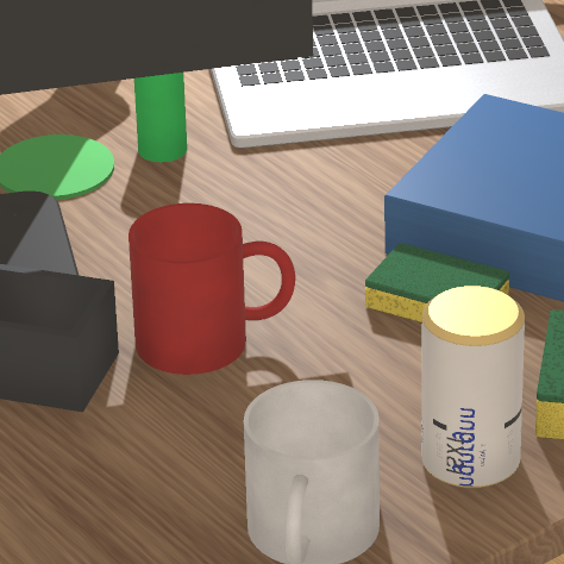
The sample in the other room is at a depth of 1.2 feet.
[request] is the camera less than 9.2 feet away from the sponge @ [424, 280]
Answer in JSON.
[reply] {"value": true}
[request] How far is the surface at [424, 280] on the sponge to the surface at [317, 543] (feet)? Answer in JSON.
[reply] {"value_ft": 1}
